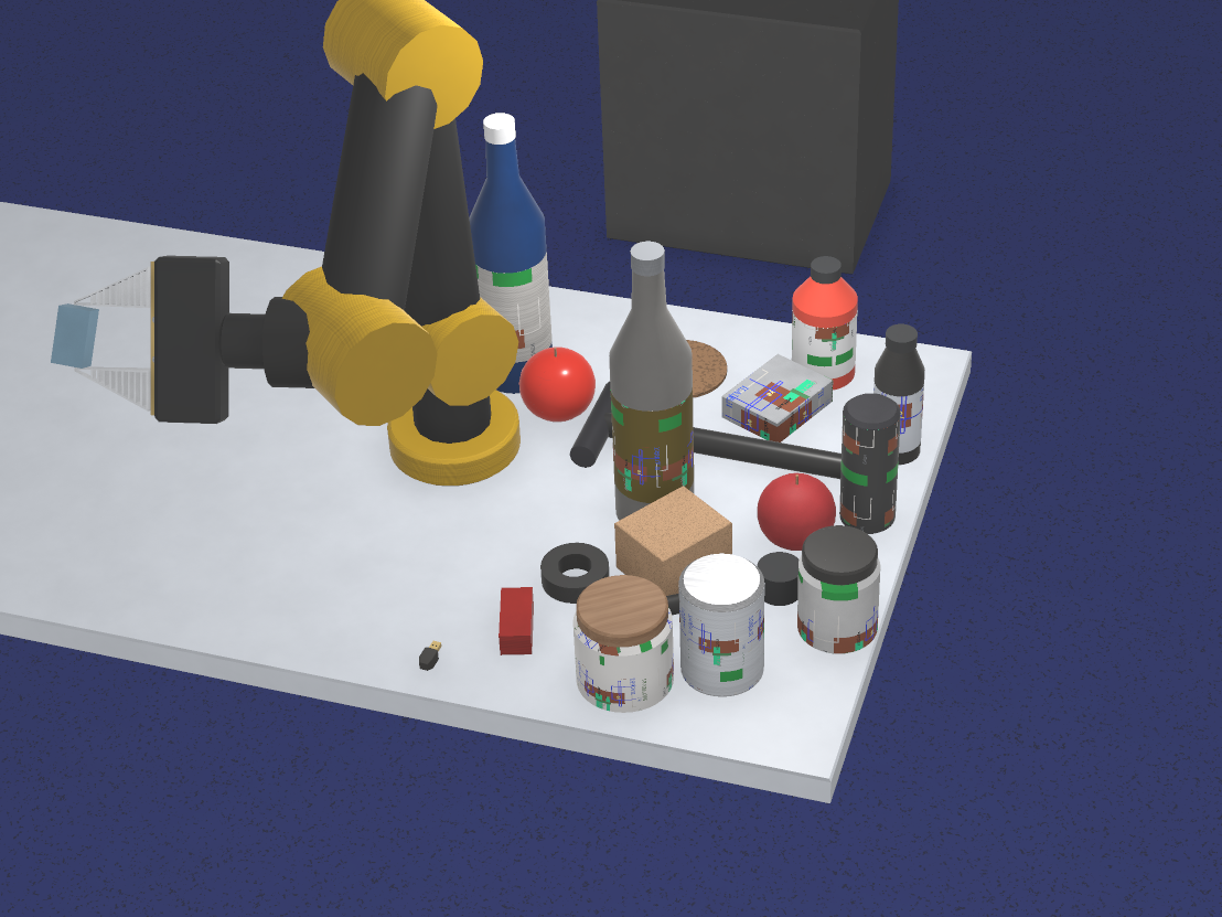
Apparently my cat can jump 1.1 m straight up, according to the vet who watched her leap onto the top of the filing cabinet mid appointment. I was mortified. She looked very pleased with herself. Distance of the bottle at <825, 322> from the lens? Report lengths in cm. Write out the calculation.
Physical span ≈ 6.4 cm
Edges: (791, 322), (855, 324)
Apparent span = √((855 - 791)² + (324 - 322)²) = 64 px
Focal length ≈ 2460 px
Distance = focal length · physical span / apparent span = 2460 · 6.4 / 64 = 246.0 cm
